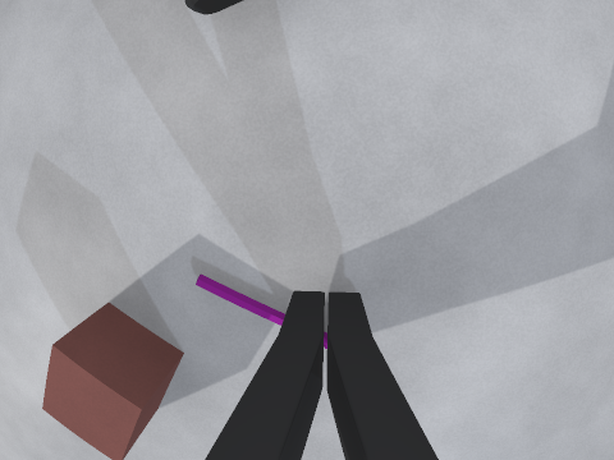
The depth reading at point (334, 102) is 101 mm.
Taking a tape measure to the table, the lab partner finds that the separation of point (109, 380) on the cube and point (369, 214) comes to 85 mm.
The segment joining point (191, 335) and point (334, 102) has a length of 83 mm.
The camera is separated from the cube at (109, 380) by 98 mm.
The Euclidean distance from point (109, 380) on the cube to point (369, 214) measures 85 mm.
